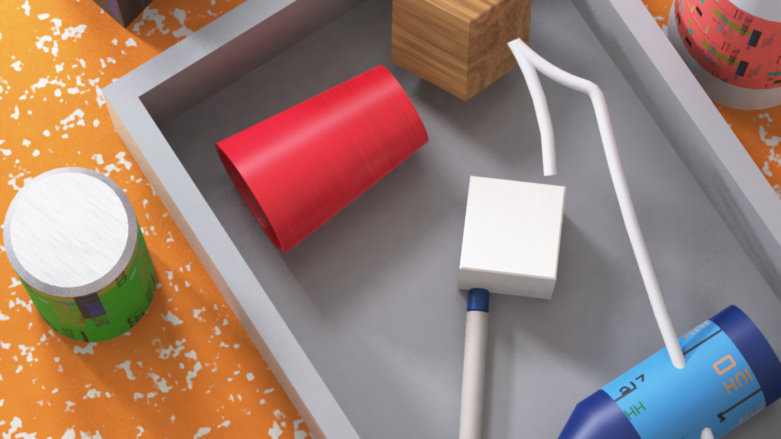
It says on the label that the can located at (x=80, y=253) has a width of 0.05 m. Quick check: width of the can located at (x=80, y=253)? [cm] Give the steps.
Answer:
True size = 5.0 cm (your figure)
So the width is 5.0 cm.
